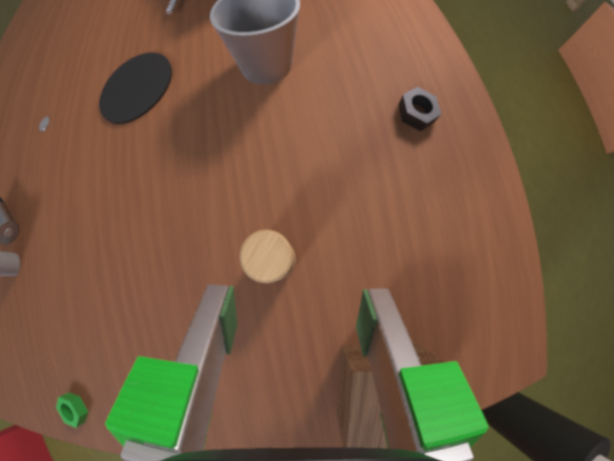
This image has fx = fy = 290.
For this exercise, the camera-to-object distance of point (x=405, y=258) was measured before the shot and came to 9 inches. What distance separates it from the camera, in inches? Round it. 9
